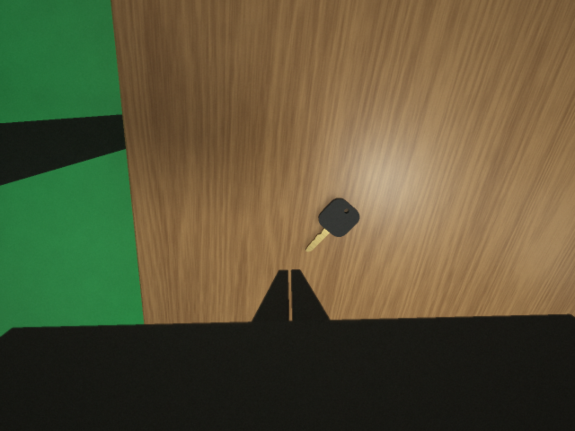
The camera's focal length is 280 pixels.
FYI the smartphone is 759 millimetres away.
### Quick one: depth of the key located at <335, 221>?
Estimated at 223 millimetres.

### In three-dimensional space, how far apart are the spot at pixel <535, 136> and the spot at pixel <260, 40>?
Around 204 millimetres.

